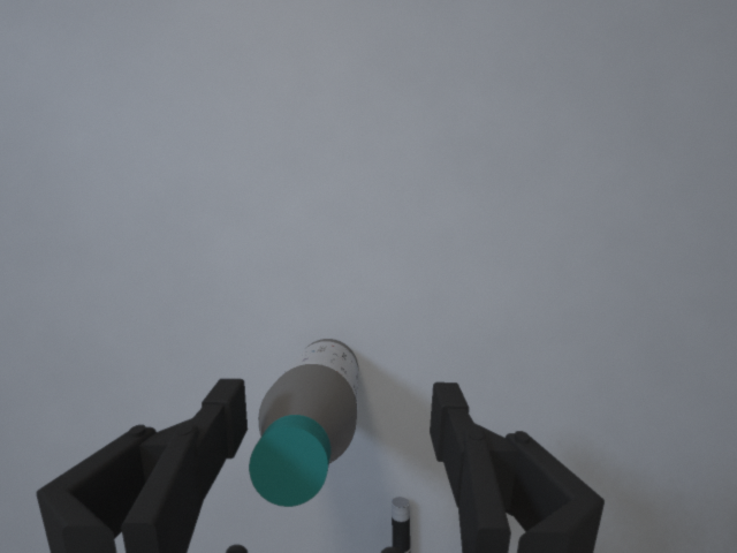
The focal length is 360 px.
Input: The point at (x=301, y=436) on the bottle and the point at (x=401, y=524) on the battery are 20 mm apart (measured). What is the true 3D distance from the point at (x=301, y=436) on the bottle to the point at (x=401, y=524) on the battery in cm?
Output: I think there's been a mix-up: it looks like 19.6 cm, not 20 mm.
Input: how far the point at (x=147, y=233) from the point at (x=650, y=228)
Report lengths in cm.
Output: 41.3 cm.
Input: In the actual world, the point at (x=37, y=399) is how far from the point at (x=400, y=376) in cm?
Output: 29.1 cm.
